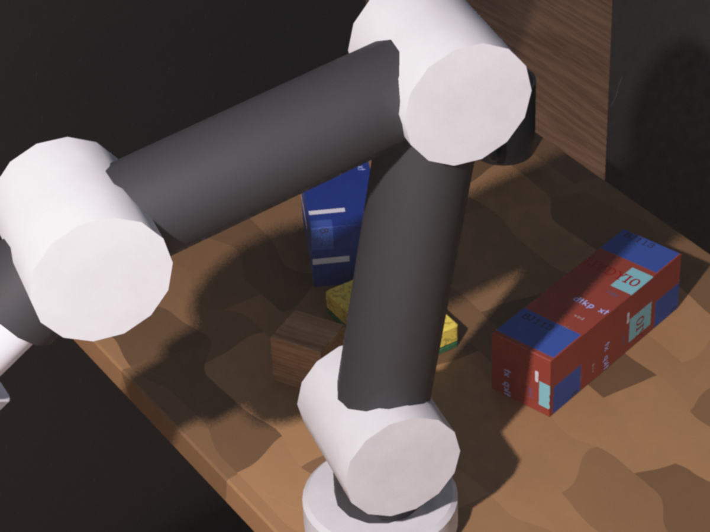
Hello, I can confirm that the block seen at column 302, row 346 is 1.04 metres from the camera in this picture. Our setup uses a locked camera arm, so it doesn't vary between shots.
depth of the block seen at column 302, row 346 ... 1.04 metres
